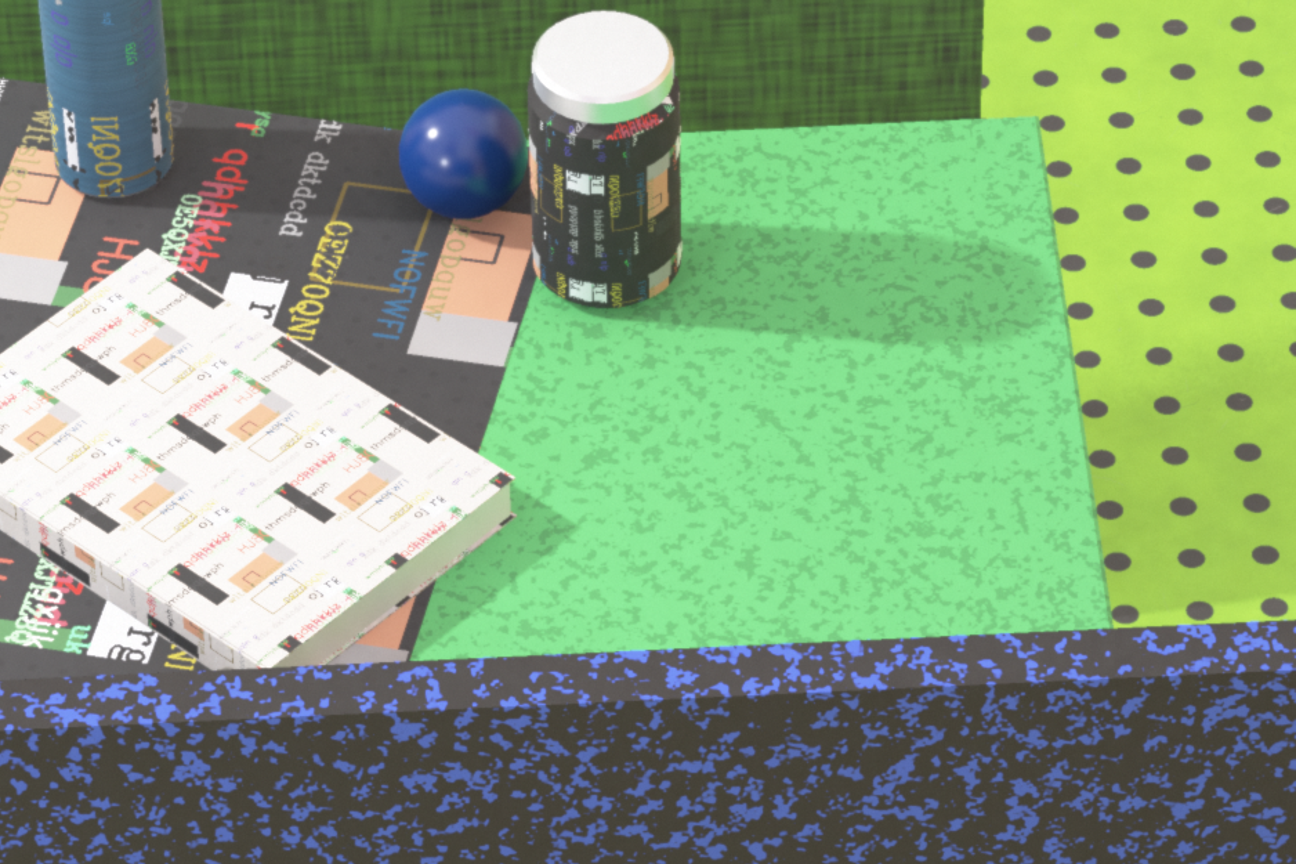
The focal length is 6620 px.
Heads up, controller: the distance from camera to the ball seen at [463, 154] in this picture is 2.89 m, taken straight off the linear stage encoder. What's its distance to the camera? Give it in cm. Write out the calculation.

Distance from the camera ≈ 289.0 cm (as stated)
There's nothing to calculate: the depth is 289.0 cm.
